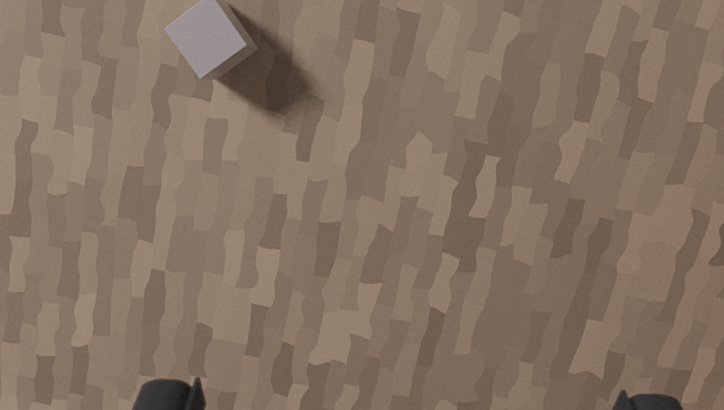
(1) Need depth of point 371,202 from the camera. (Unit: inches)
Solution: 17 in
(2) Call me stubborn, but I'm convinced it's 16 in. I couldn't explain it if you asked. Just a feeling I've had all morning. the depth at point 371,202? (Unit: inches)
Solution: 17 in
